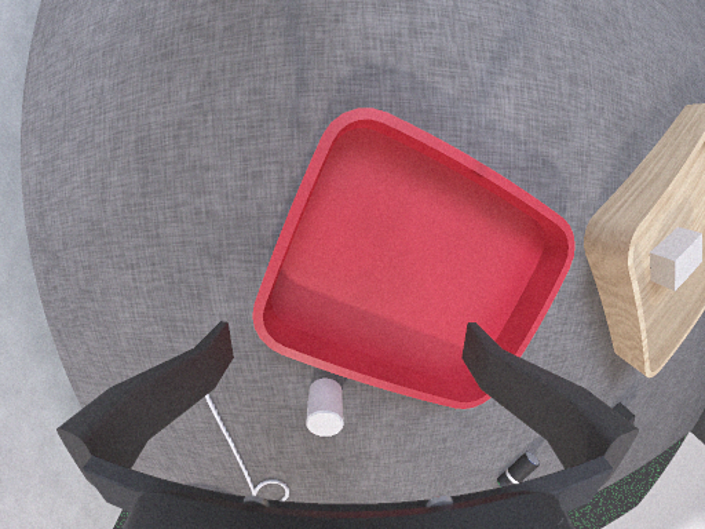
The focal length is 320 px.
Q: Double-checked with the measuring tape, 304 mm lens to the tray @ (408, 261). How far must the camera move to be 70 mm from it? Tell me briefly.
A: Going by the figure you gave, it's 234 mm.
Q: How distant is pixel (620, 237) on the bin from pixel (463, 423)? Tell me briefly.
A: I get 304 mm.
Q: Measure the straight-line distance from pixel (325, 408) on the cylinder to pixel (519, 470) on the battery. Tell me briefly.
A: 362 mm
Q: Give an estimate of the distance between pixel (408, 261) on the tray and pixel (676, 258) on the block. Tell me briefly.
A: 395 mm
